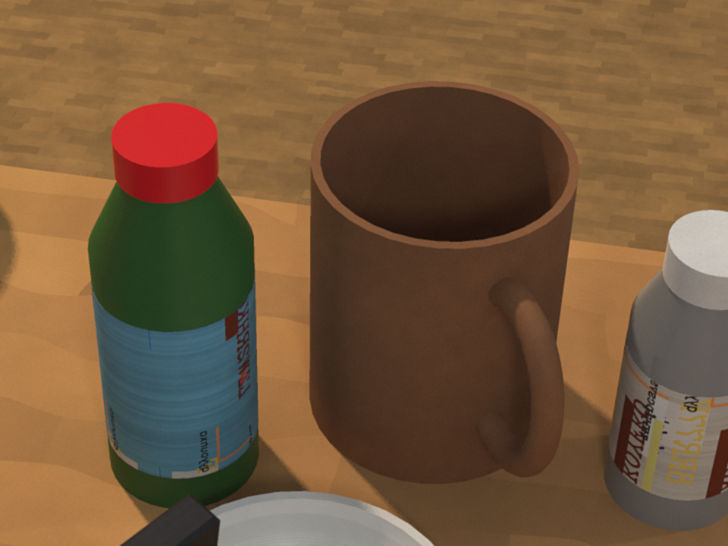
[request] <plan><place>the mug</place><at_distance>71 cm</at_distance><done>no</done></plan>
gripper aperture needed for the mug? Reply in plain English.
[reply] The mug measures 8 cm across.
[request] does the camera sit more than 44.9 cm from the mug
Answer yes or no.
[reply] Yes
